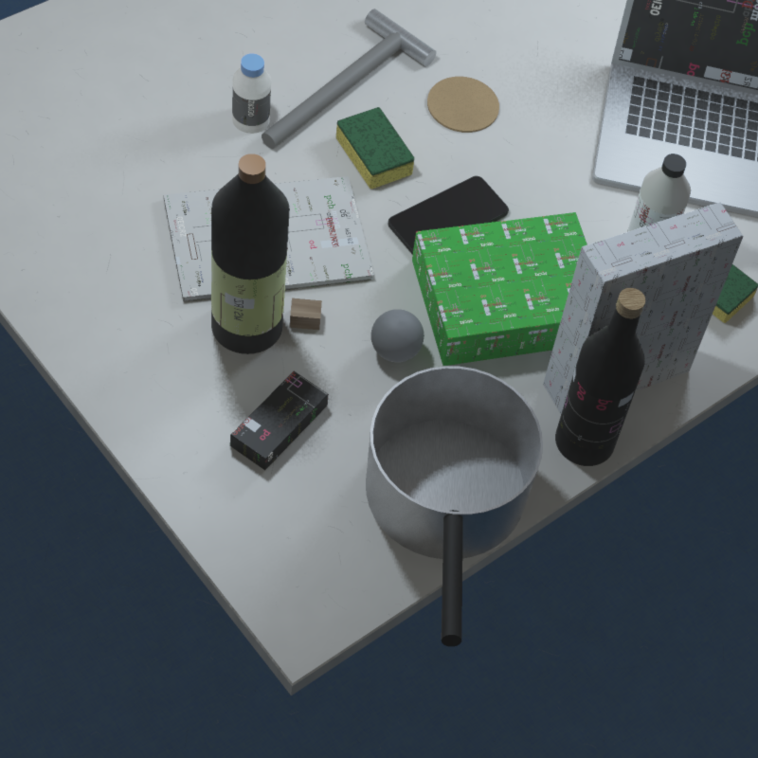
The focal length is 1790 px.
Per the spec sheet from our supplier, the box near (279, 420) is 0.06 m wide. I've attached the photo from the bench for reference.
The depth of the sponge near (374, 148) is 2.38 m.
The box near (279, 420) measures 0.06 m across.
